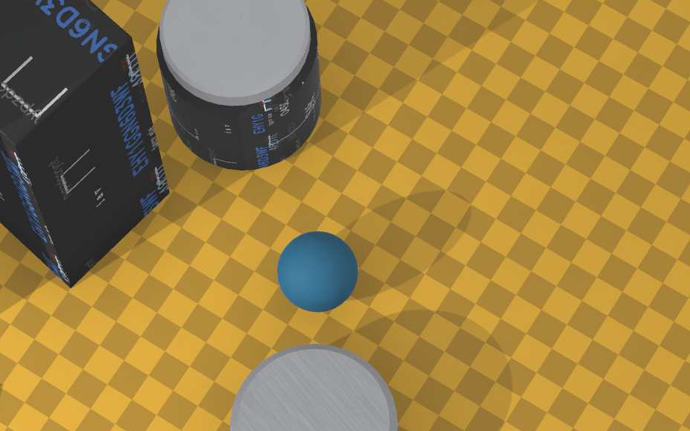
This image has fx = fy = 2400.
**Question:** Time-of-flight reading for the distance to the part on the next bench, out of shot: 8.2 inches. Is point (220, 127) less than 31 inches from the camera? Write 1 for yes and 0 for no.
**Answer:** 0

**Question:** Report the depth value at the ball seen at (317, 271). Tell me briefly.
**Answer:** Maybe 48.6 inches.

